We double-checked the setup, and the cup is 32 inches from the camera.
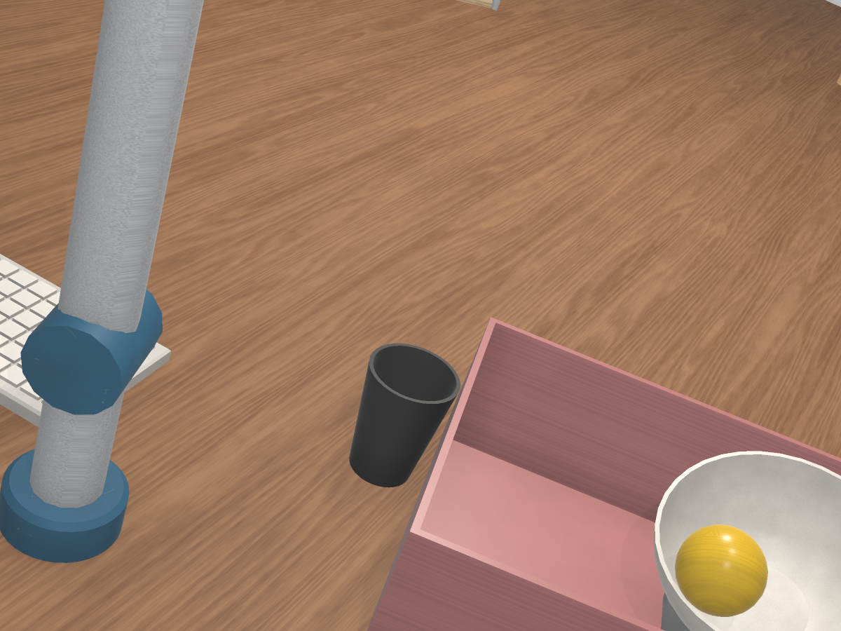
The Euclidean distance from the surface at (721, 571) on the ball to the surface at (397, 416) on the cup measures 10 inches.
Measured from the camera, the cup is 32 inches away.
